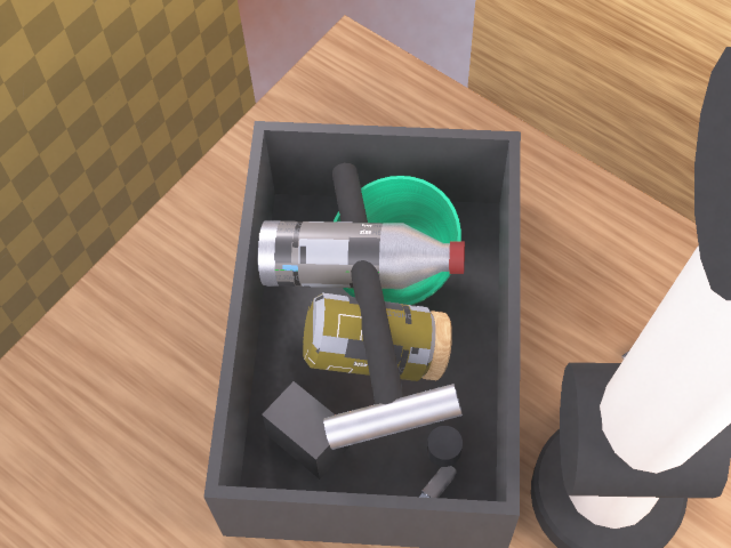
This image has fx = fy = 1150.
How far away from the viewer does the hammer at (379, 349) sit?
96.7 cm

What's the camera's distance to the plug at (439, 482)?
105.4 cm

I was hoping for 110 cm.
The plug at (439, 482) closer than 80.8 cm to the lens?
no

